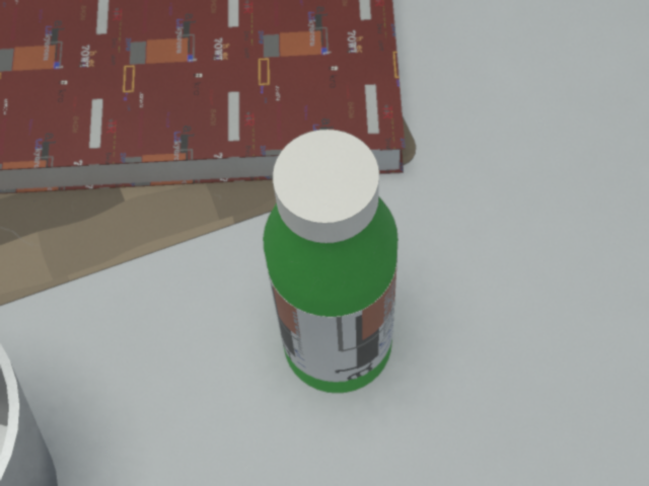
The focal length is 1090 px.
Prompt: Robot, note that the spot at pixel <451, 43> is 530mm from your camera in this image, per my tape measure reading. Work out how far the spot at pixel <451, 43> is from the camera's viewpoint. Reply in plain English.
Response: The spot at pixel <451, 43> is at a depth of 530mm.

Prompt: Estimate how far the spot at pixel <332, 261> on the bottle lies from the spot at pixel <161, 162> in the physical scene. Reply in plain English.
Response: The direct distance between the spot at pixel <332, 261> on the bottle and the spot at pixel <161, 162> works out to 160mm.

